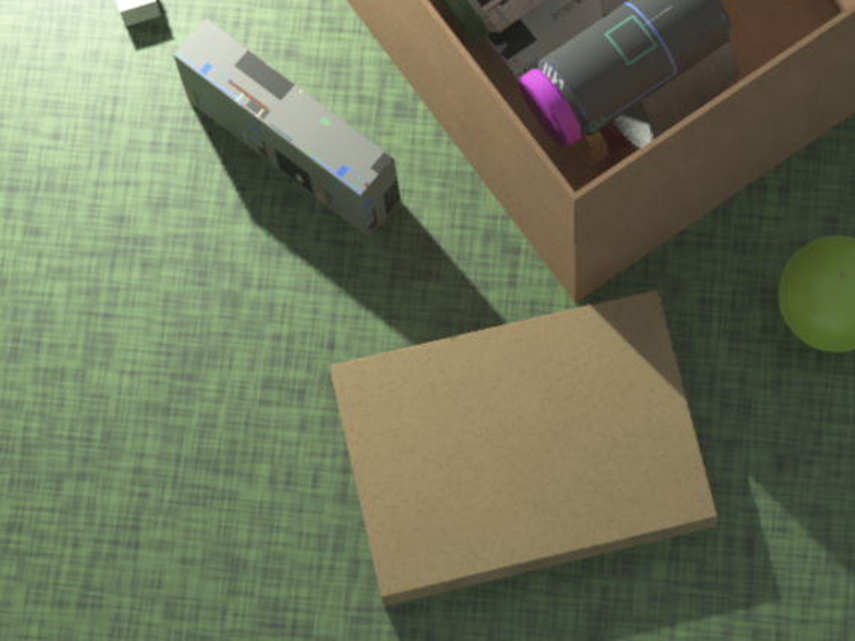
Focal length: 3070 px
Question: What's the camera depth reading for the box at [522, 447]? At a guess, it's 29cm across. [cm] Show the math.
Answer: Real size ≈ 24.2 cm
Endpoints: (356, 485), (688, 407)
Apparent size = √((688 - 356)² + (485 - 407)²) = 341 px
Distance from the camera = focal length · real size / apparent size = 3070 · 24.2 / 341 = 217.9 cm
